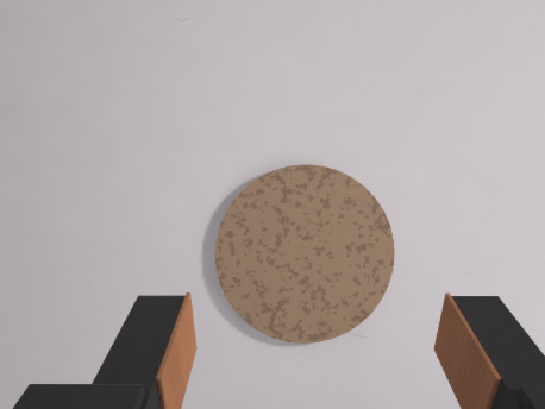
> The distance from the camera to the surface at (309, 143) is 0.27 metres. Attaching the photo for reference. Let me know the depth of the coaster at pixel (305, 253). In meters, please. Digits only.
0.268
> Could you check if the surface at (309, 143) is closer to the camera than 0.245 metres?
nope
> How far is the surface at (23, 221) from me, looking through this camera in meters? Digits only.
0.268
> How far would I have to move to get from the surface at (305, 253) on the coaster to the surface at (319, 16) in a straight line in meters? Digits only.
0.158
